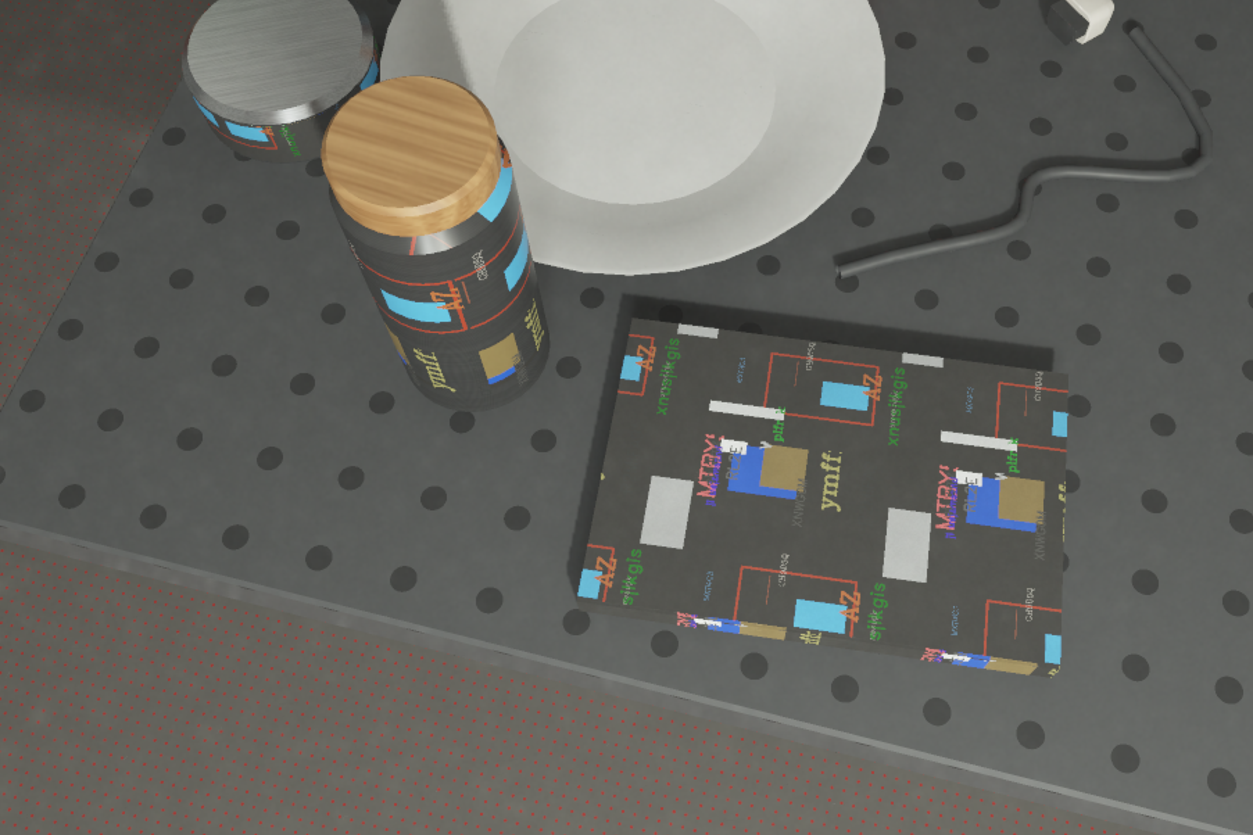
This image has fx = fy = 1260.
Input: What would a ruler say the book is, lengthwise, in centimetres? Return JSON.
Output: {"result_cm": 18.2}
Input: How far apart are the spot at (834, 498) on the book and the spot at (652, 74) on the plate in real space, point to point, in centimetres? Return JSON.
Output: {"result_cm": 23.2}
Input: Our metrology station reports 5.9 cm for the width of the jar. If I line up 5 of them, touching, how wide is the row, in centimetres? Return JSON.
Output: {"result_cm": 29.5}
